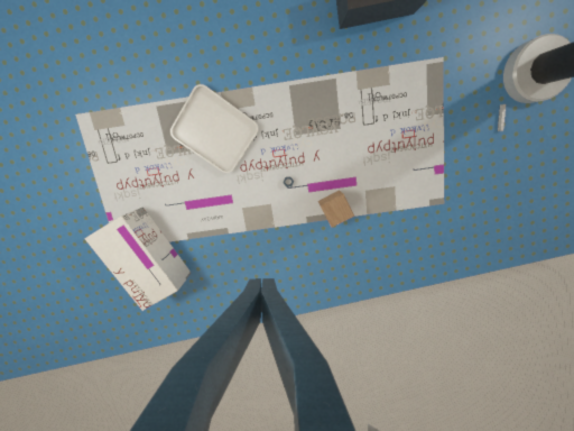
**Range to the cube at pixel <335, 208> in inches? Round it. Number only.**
17

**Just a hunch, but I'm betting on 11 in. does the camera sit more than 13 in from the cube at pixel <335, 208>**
Yes.

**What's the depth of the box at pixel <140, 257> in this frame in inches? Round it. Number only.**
17

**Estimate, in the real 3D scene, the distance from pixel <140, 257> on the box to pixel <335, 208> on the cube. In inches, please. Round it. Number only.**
12

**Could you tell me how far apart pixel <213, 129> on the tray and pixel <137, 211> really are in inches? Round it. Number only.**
7

